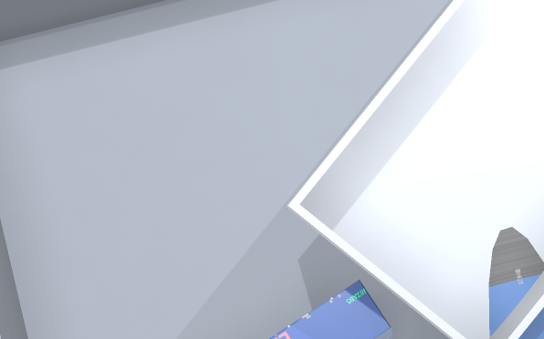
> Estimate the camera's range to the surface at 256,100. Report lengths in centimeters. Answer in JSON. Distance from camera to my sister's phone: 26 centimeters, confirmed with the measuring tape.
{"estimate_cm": 161}
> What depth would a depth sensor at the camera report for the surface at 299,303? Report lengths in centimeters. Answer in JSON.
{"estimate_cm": 159}
